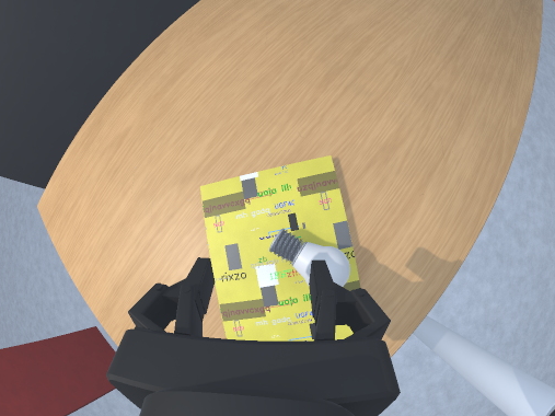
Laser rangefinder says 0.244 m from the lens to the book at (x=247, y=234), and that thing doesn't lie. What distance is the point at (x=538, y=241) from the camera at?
0.87 m
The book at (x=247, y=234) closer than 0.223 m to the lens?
Nope
